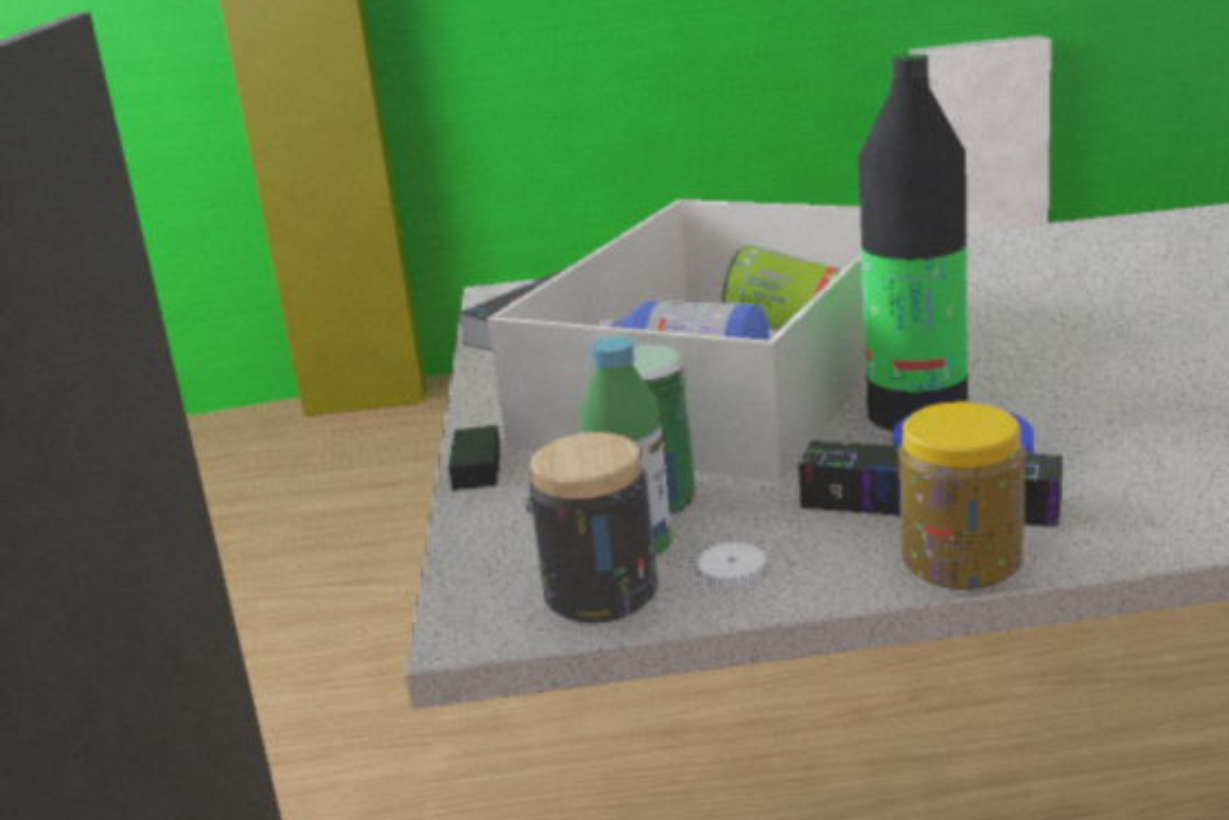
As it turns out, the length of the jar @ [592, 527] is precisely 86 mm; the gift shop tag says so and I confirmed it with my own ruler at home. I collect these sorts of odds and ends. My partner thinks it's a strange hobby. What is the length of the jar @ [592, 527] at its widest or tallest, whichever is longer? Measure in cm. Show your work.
Real size = 8.6 cm (your figure)
So the length is 8.6 cm.
